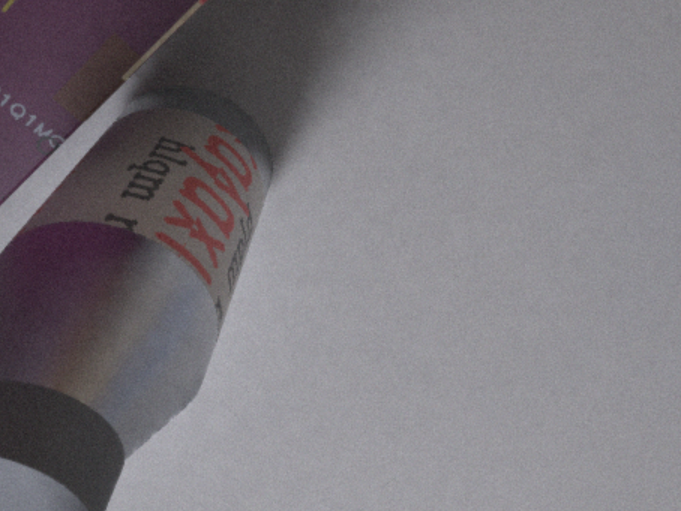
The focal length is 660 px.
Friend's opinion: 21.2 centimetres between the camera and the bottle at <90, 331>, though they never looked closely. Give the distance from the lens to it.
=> about 11.4 centimetres
